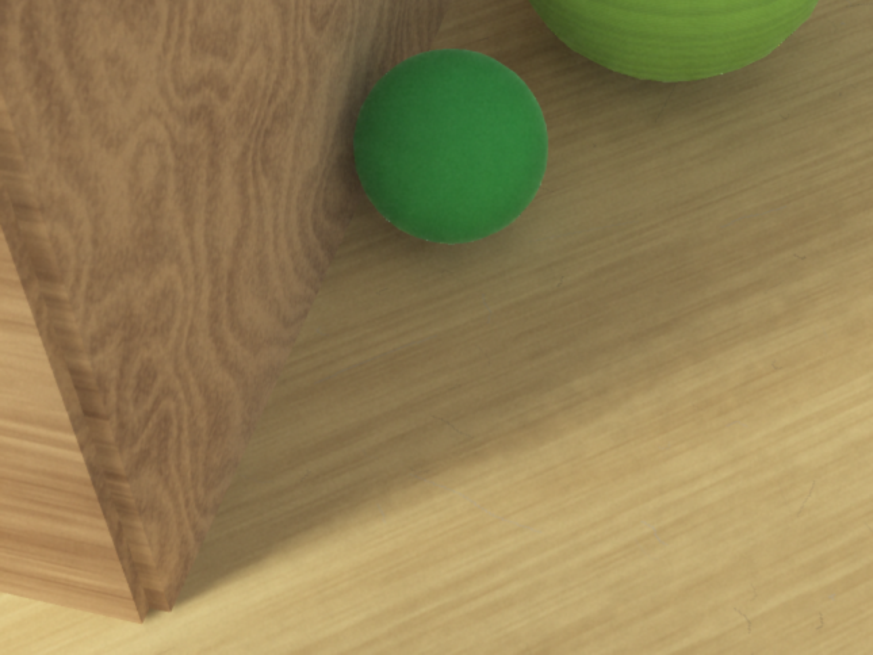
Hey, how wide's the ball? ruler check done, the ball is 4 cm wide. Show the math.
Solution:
Real size = 4.0 cm (from the question)
So the width is 4.0 cm.
